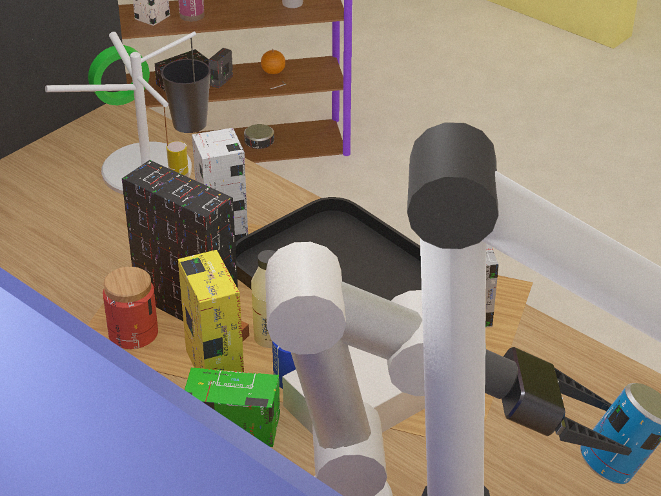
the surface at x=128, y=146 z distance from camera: 2.35 metres
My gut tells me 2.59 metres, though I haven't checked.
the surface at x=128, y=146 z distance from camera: 2.35 metres
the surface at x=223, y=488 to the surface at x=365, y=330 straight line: 0.32 metres
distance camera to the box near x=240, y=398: 1.77 metres
